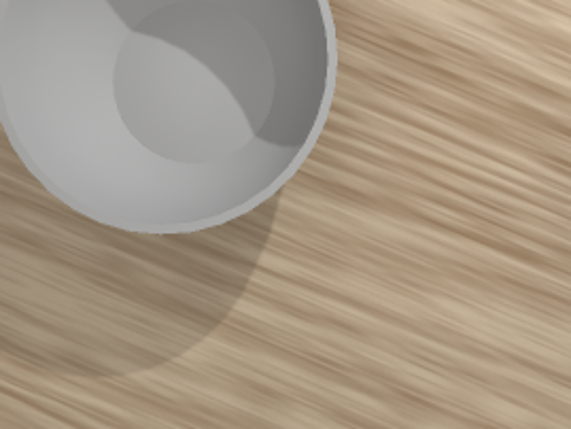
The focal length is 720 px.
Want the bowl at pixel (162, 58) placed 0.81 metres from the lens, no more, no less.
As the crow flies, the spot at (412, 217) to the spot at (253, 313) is 0.07 metres.
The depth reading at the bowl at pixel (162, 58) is 0.27 metres.
